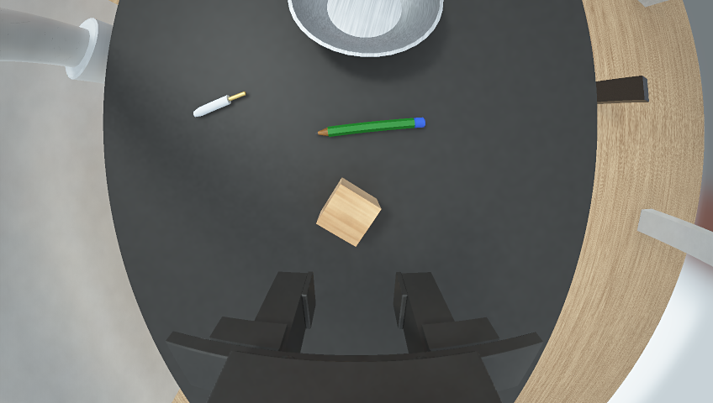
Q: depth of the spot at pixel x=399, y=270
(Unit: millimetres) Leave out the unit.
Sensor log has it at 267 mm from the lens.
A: 267
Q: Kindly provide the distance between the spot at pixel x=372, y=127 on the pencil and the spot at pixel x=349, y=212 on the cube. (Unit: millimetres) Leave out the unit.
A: 79
